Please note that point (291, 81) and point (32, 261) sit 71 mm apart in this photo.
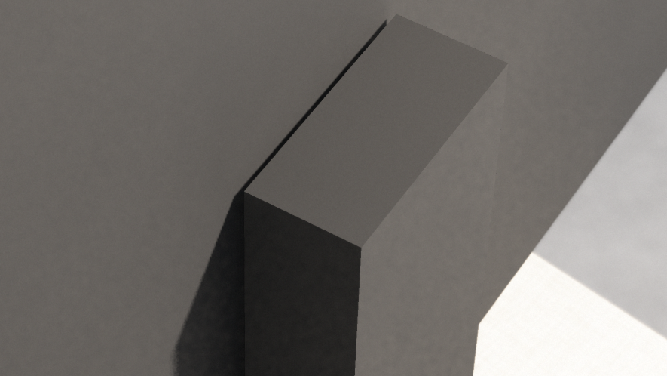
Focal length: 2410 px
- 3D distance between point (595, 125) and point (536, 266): 134 mm
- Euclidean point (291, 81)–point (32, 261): 71 mm
